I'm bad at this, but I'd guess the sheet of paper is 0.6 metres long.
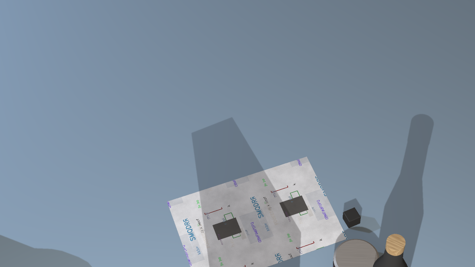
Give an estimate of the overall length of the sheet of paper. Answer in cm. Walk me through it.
Distance ≈ 151.1 cm
Edges: (183, 246), (326, 196)
Apparent size = sqrt((326 - 183)^2 + (246 - 196)^2) = 151 px
Focal length ≈ 780 px
True size = distance * apparent size / focal length = 151.1 * 151 / 780 = 29.3 cm
